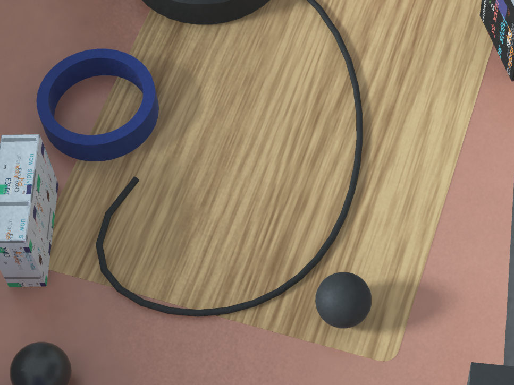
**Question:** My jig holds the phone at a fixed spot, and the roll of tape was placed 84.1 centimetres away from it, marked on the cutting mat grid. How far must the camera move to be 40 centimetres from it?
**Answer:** 44.1 centimetres

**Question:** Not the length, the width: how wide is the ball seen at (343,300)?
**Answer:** Approx. 3.2 centimetres

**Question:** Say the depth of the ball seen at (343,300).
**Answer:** Approx. 72.9 centimetres

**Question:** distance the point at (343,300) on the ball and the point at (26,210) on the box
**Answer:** Approx. 18.6 centimetres

